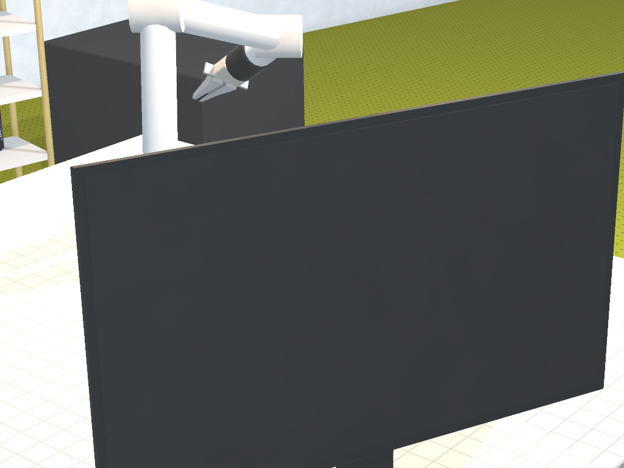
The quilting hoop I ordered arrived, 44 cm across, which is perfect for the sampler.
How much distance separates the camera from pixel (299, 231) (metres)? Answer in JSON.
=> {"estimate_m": 1.3}
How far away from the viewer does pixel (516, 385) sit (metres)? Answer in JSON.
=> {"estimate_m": 1.49}
